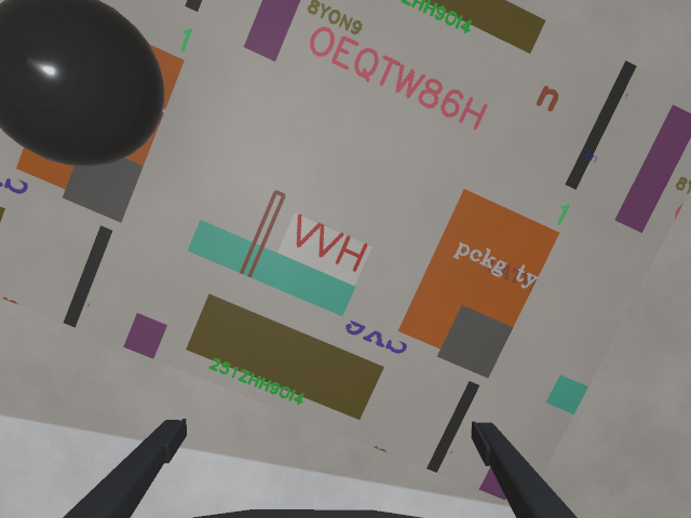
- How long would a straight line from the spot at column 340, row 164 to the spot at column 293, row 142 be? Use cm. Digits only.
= 2.8
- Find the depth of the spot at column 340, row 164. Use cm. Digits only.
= 25.2
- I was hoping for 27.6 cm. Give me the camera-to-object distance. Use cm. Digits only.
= 25.2
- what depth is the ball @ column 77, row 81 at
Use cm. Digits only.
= 17.7
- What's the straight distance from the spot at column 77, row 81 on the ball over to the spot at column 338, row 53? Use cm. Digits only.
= 12.8
